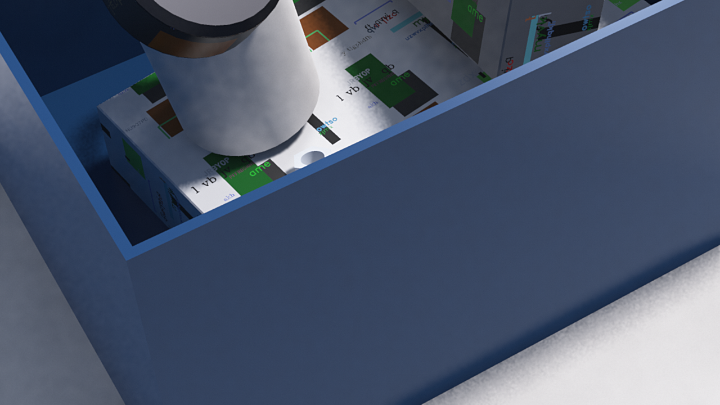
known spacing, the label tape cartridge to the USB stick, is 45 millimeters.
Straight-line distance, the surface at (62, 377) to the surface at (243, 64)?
191 millimeters
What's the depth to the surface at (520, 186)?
639 millimeters
